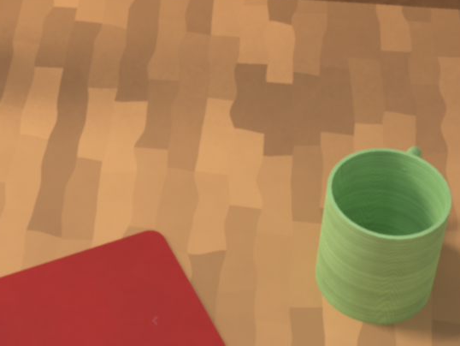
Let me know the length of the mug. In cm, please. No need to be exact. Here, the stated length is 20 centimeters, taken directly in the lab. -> 20
